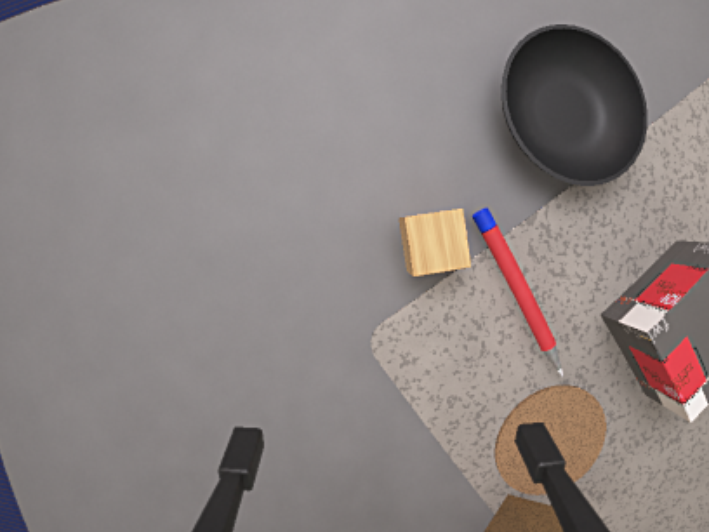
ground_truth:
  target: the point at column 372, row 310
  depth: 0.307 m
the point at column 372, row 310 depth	0.307 m
